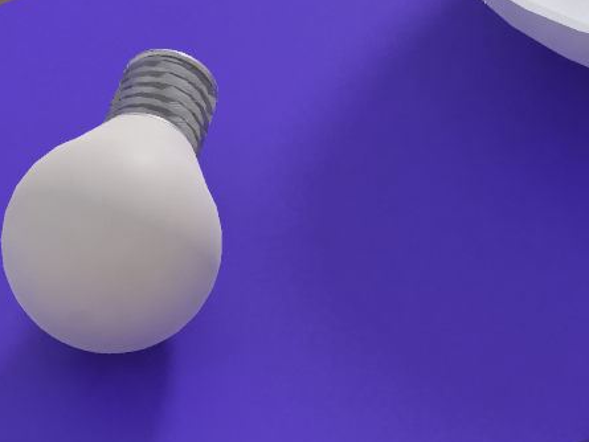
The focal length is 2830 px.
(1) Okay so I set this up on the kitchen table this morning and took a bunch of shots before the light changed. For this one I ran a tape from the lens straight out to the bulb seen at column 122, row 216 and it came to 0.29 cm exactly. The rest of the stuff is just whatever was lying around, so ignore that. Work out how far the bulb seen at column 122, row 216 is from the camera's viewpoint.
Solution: That 0.29 cm doesn't fit this picture. I'd estimate 66.1 cm.
